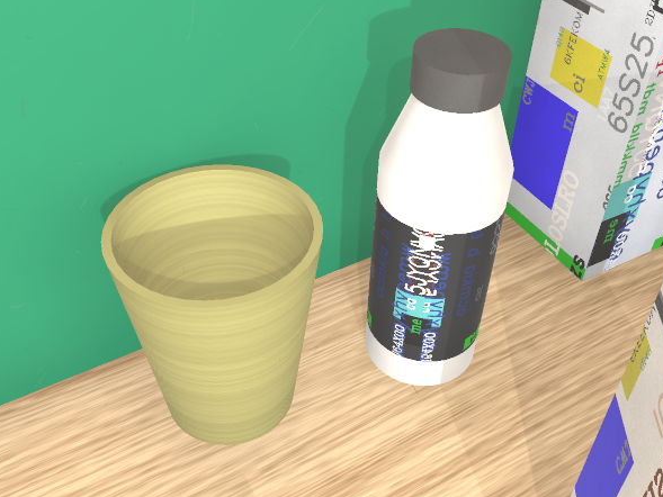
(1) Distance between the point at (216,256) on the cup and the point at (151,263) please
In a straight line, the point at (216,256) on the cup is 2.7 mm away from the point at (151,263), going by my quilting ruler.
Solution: 2.7 mm can't be right. It looks like about 2.7 centimetres.
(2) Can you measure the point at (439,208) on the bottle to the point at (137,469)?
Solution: 14.2 centimetres.
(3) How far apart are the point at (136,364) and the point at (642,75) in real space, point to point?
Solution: 22.5 centimetres.
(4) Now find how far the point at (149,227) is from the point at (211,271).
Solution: 3.5 centimetres.
